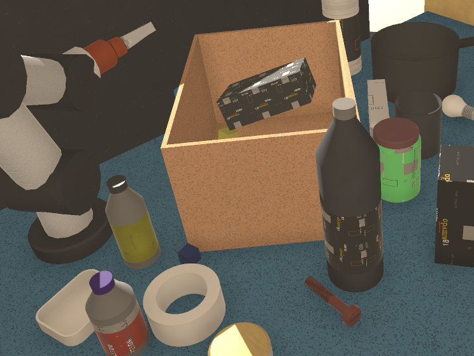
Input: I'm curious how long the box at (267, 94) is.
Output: 0.179 m
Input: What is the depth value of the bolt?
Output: 0.834 m
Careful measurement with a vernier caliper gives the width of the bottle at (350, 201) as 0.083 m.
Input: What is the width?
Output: 0.083 m
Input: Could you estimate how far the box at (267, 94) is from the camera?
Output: 1.019 m
